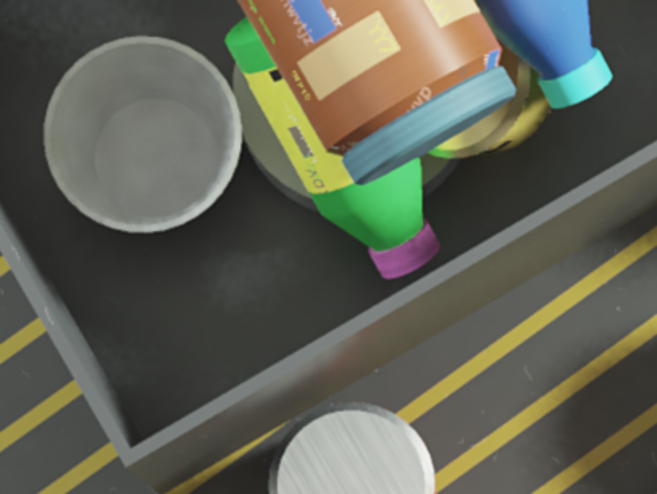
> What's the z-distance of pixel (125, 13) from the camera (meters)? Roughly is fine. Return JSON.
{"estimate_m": 2.1}
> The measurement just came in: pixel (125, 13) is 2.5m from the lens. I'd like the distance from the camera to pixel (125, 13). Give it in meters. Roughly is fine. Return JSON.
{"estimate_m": 2.5}
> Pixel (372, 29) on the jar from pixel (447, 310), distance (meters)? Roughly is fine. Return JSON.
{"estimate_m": 0.2}
